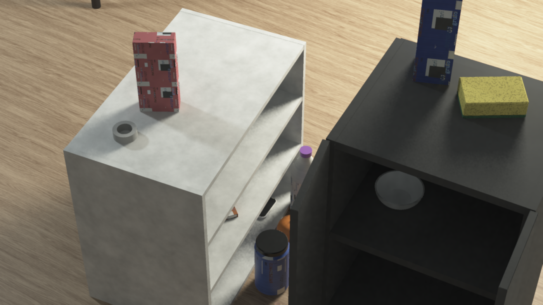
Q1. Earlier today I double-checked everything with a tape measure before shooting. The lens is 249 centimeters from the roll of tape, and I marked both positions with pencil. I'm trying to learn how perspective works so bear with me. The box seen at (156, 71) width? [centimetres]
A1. 10 centimeters

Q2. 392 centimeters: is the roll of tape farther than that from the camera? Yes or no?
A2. No

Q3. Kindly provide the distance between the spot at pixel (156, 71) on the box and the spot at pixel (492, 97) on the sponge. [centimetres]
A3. 79 centimeters

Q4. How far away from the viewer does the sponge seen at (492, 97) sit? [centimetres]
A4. 214 centimeters

